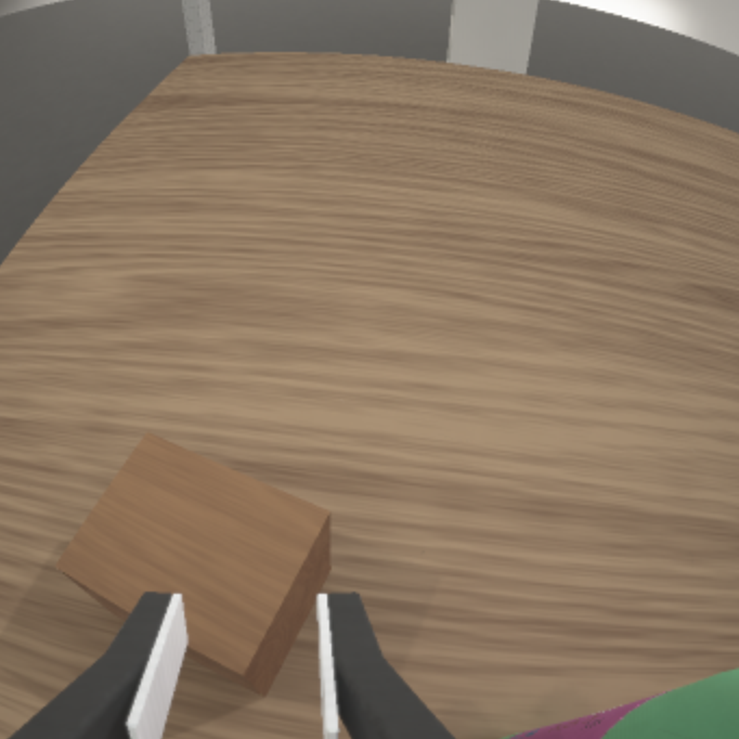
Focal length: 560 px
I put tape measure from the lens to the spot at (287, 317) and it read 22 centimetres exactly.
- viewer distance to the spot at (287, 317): 22 centimetres.
